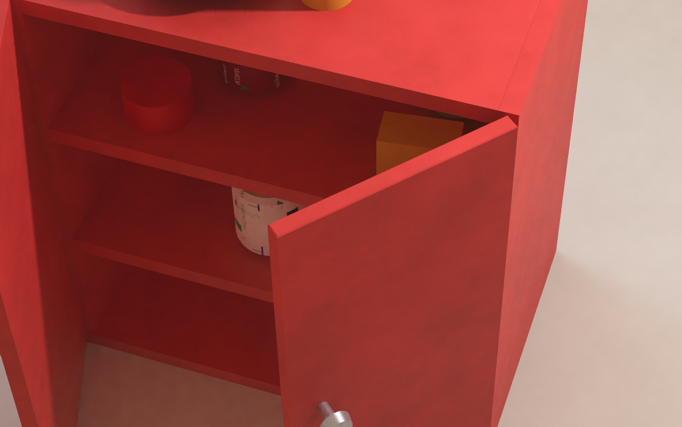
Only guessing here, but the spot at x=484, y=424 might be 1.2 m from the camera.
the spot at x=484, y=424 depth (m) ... 1.54
